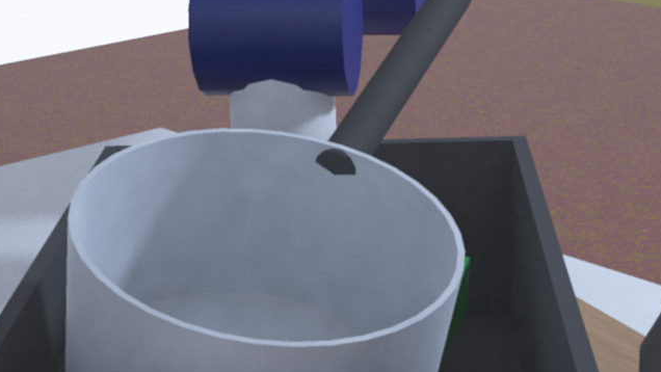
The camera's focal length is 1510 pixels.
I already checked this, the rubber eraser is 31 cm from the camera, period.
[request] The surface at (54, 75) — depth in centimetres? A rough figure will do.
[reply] 550 cm
